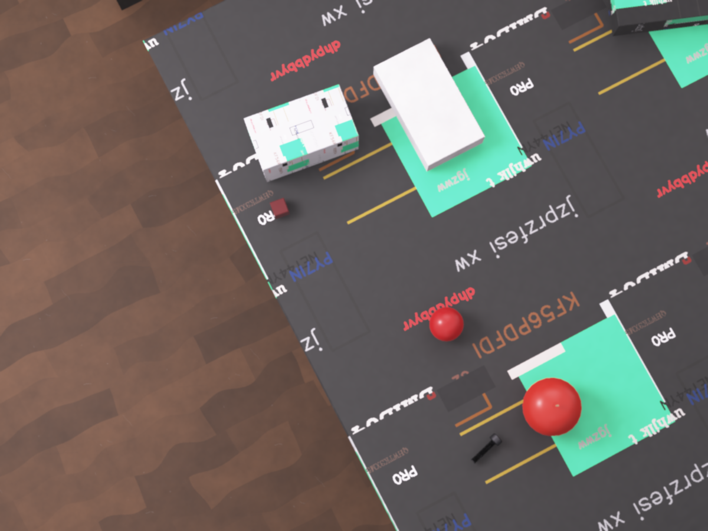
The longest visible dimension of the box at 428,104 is 15 centimeters.
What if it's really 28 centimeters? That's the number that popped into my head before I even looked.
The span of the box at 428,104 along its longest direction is 15 centimeters.
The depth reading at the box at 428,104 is 151 centimeters.
